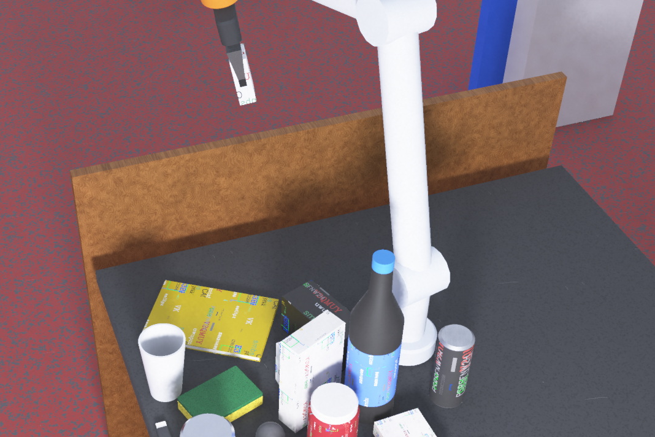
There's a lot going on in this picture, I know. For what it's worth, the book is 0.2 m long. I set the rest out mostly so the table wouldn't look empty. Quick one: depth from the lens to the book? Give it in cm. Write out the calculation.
True span ≈ 20.0 cm (given)
Edges: (152, 309), (269, 330)
Span in the image = sqrt((269 - 152)^2 + (330 - 309)^2) = 119 px
Focal length ≈ 1070 px
Depth = focal length * true span / span in the image = 1070 * 20.0 / 119 = 179.8 cm
